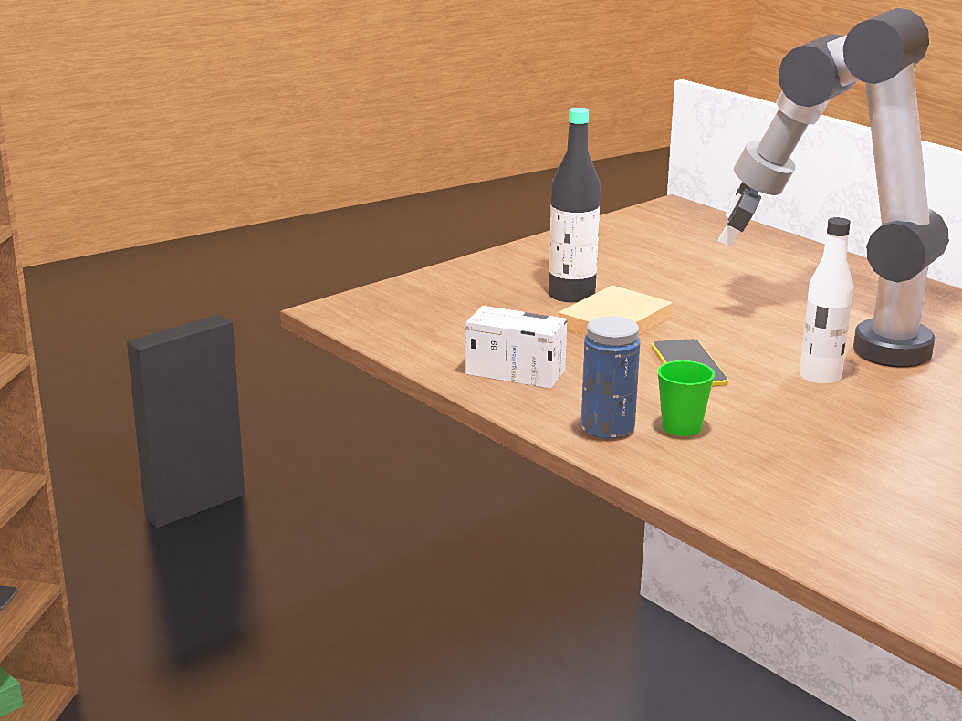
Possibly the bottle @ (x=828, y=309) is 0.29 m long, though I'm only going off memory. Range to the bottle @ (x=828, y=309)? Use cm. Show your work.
Physical size ≈ 23.8 cm
Edges: (819, 383), (839, 217)
Apparent size = √((839 - 819)² + (383 - 217)²) = 167 px
Focal length ≈ 1500 px
Distance = focal length × physical size / apparent size = 1500 × 23.8 / 167 = 213.8 cm
